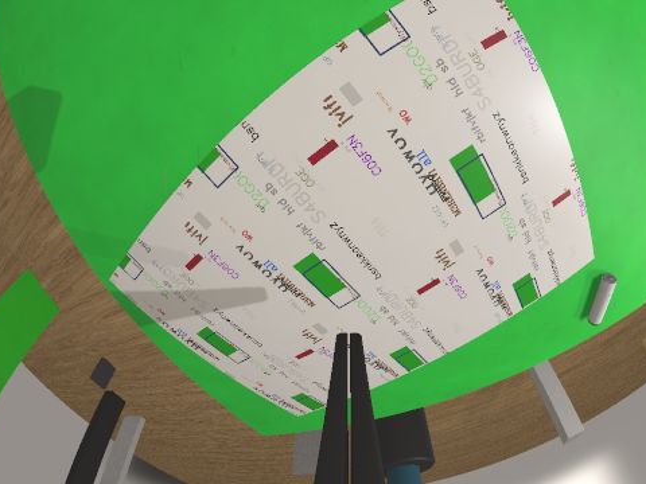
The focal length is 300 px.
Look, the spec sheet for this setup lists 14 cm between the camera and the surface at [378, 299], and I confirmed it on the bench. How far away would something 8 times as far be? 112 cm
